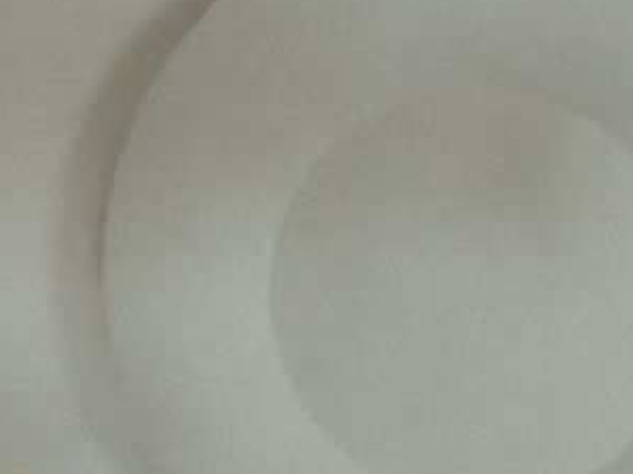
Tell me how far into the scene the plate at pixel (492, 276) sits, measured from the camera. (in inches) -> Measured from the camera, the plate at pixel (492, 276) is 8.7 inches away.
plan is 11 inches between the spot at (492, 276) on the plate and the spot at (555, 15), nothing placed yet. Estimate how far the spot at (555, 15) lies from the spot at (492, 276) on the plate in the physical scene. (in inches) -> Measured in 3D, the distance from the spot at (492, 276) on the plate to the spot at (555, 15) is 2.7 inches.
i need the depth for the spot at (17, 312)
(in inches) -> The distance from the camera to the spot at (17, 312) is 10.5 inches.
